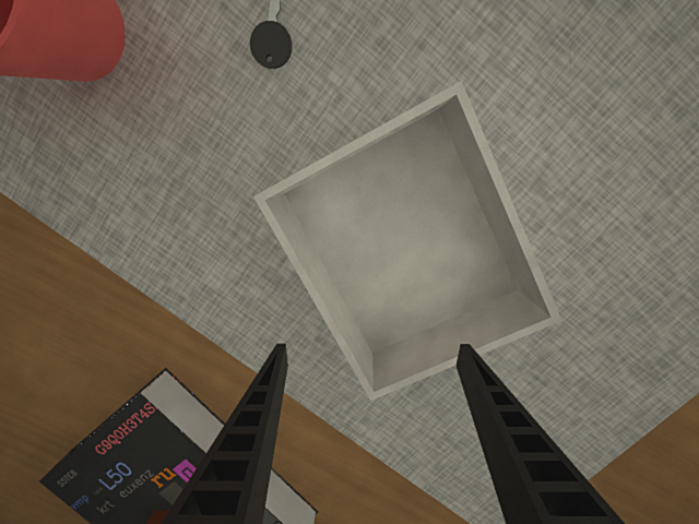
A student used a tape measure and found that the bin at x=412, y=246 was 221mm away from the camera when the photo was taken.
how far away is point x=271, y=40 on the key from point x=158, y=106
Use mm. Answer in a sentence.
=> The direct distance between point x=271, y=40 on the key and point x=158, y=106 works out to 75mm.
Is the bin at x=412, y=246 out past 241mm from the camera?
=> No.
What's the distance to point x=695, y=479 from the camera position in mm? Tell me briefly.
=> The distance between the lens and point x=695, y=479 is 258mm.
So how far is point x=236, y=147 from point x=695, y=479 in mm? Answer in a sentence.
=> The direct distance between point x=236, y=147 and point x=695, y=479 works out to 379mm.
